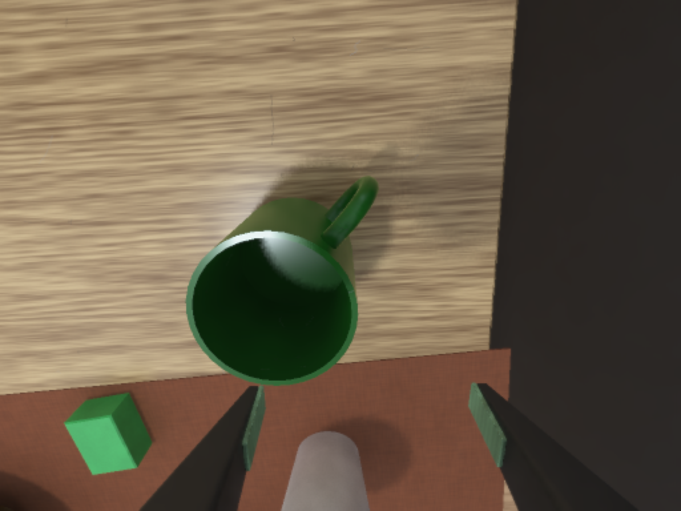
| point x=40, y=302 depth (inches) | 10.4 |
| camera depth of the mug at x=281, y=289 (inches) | 10.1 |
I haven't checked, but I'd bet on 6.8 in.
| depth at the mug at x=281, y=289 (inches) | 10.1 |
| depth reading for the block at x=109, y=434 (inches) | 10.6 |
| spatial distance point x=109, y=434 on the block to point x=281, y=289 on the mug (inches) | 6.7 |
